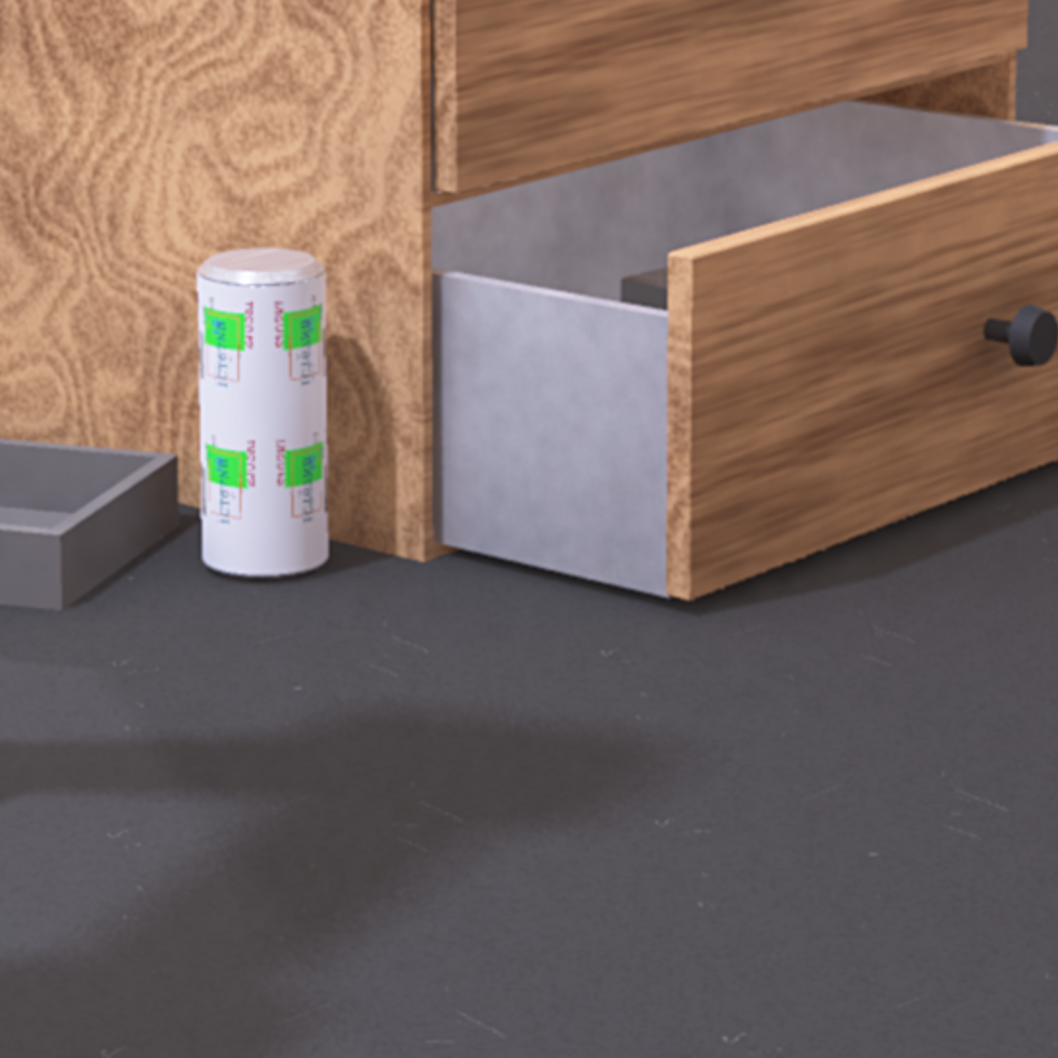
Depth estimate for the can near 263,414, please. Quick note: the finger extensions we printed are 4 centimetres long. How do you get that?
Physical span ≈ 5.2 cm
Endpoints: (202, 416), (325, 415)
Span in pixels = sqrt((325 - 202)^2 + (416 - 415)^2) = 123 px
Focal length ≈ 4440 px
Distance from the camera = focal length * physical span / span in pixels = 4440 * 5.2 / 123 = 187.7 cm
